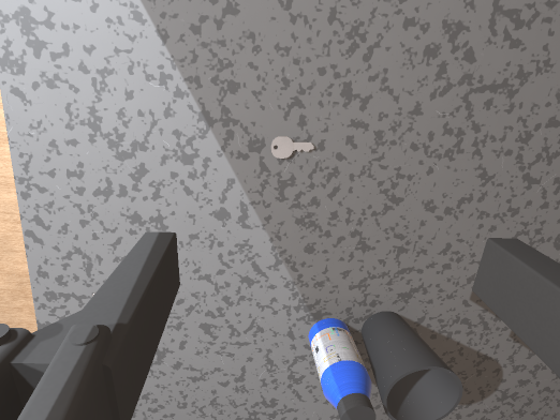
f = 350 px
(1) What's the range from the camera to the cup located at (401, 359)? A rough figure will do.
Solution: 32 cm, roughly.
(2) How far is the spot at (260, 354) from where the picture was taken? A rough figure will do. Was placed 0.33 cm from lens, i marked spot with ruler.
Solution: I think there's been a mix-up: it looks like 39 cm, not 0.33 cm.
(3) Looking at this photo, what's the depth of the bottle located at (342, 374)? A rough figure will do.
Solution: That's 32 cm.
